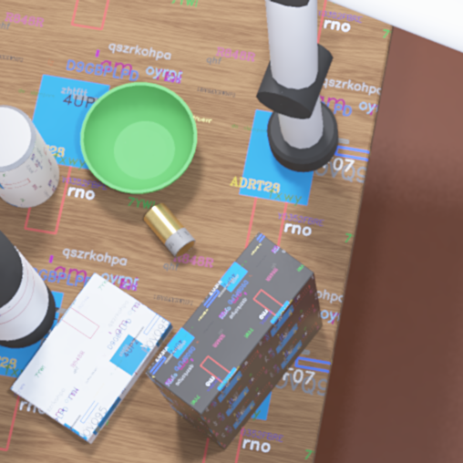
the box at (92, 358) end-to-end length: 14 cm
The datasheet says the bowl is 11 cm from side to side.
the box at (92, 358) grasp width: 9 cm
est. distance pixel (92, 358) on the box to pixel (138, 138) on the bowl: 23 cm
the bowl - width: 11 cm
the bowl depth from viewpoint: 159 cm
